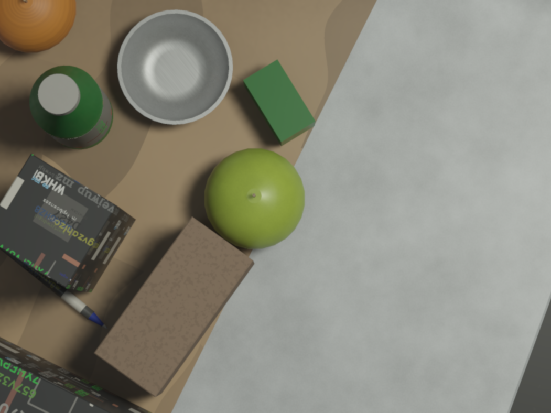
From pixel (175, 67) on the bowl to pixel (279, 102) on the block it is 0.1 meters.
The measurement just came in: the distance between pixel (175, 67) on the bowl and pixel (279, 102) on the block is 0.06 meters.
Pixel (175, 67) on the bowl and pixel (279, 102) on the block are 0.06 meters apart.
